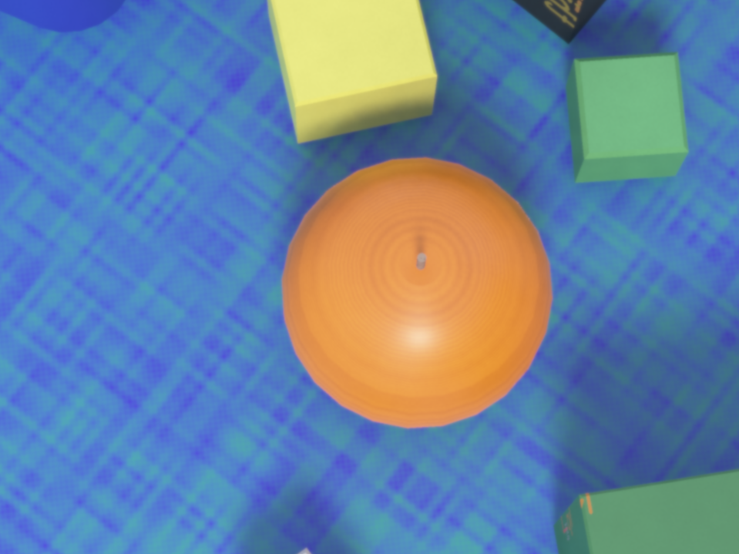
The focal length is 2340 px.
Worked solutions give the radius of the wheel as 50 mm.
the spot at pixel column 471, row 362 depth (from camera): 655 mm
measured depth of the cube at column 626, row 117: 702 mm
